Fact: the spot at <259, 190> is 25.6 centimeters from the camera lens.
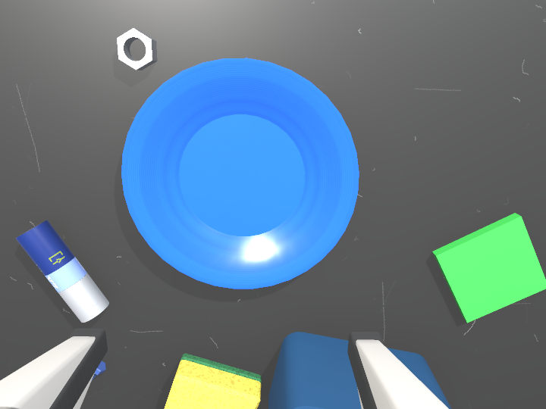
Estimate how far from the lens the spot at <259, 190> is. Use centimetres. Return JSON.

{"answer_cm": 25.6}

